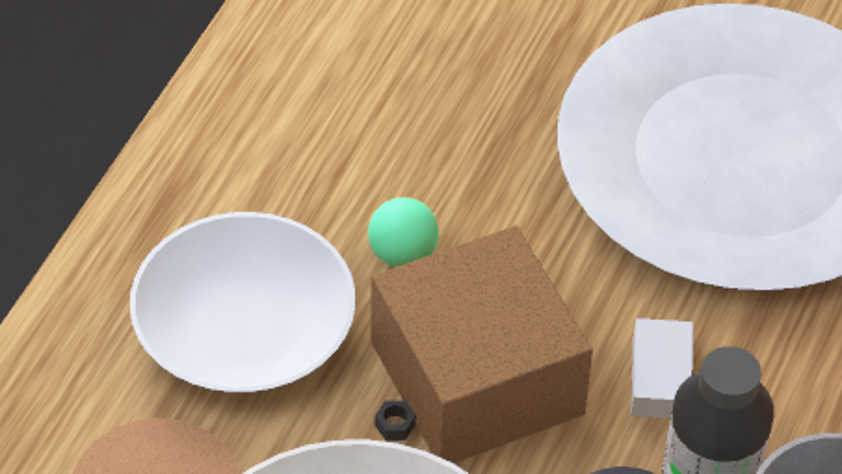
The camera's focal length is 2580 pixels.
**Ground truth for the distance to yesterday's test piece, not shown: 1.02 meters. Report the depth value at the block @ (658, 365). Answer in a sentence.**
It's roughly 1.4 meters from the lens.

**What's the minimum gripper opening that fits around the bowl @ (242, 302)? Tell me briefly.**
Approximately 0.12 meters.

